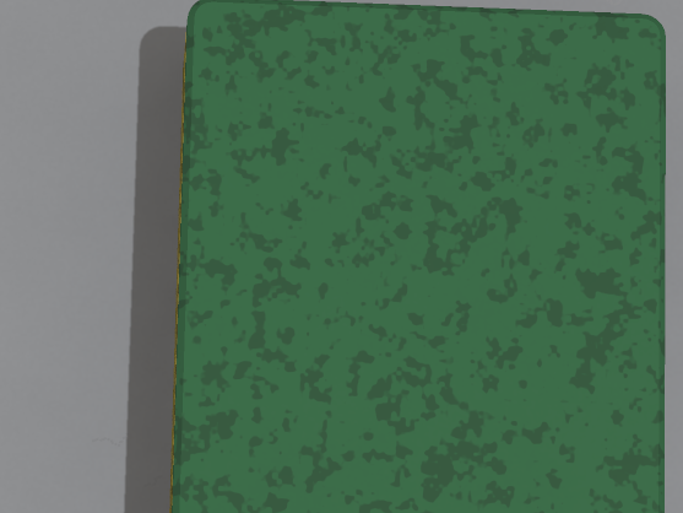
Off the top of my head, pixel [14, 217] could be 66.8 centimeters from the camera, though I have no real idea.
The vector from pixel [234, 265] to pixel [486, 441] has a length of 4.4 centimeters.
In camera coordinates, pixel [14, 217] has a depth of 53.9 centimeters.
